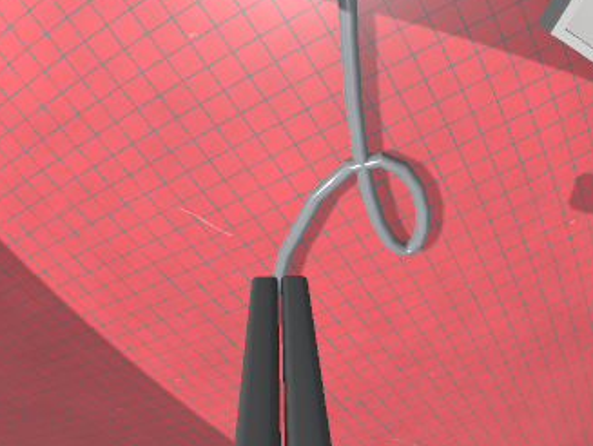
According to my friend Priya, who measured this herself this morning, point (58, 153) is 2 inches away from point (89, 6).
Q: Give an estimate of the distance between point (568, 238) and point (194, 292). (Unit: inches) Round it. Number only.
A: 6
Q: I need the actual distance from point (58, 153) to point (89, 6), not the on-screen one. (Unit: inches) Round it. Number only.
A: 2
